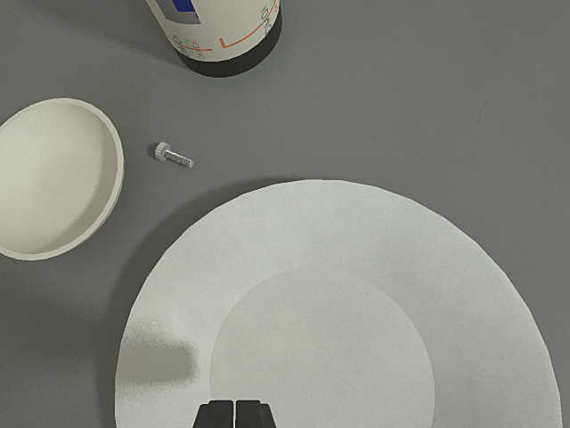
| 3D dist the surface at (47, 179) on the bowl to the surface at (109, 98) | 59 mm. |
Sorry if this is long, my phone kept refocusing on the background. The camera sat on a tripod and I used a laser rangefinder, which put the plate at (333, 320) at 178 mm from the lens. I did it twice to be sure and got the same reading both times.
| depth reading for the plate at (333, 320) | 178 mm. |
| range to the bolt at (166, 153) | 205 mm. |
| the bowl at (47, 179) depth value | 212 mm. |
